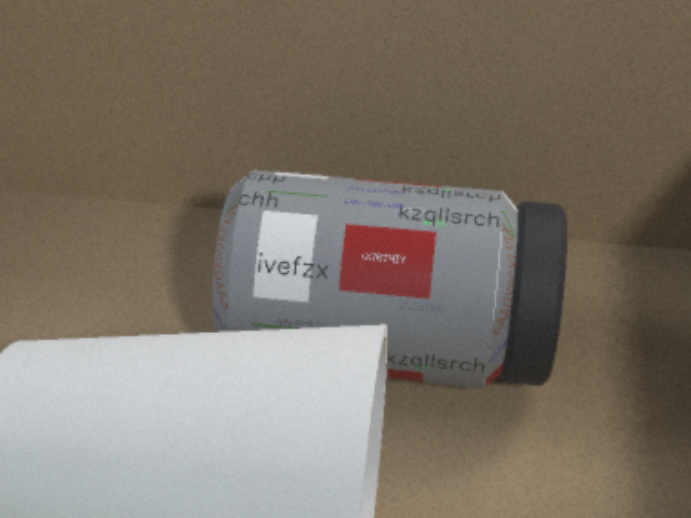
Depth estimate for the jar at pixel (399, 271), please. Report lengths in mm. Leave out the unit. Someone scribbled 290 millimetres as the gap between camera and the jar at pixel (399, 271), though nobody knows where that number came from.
369
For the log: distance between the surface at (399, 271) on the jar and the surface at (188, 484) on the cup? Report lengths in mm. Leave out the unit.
113
